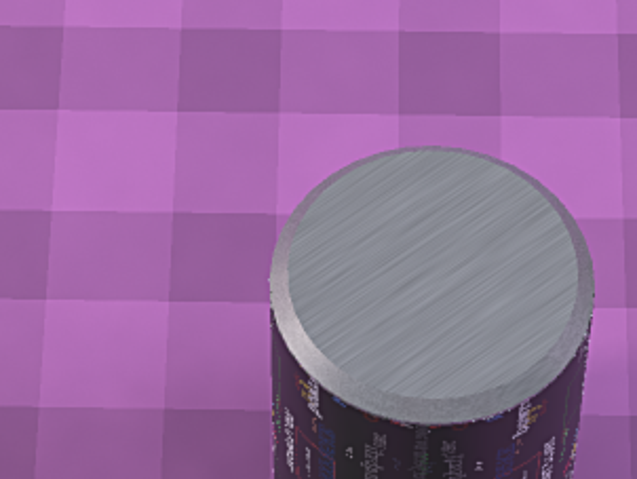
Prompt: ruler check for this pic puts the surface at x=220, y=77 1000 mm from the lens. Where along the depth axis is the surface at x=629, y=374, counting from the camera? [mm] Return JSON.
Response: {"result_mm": 951}

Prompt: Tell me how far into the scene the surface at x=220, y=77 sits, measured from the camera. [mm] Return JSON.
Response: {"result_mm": 1000}

